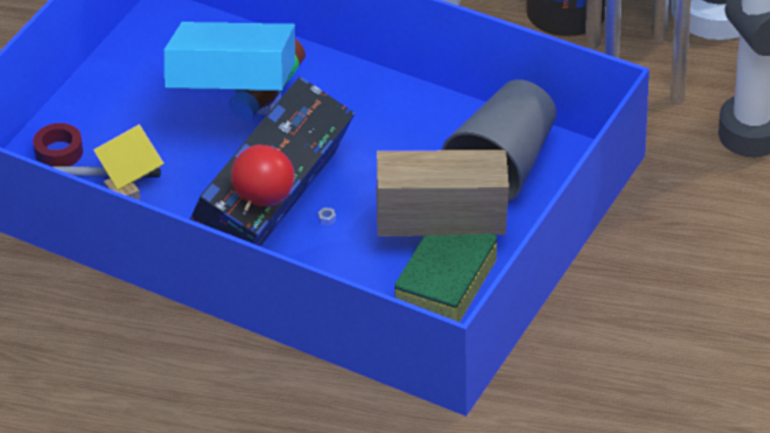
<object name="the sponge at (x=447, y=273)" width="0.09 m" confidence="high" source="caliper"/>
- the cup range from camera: 3.53 m
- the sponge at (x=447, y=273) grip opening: 0.09 m
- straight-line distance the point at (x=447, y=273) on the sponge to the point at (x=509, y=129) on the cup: 0.21 m
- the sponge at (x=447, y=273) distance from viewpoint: 3.43 m
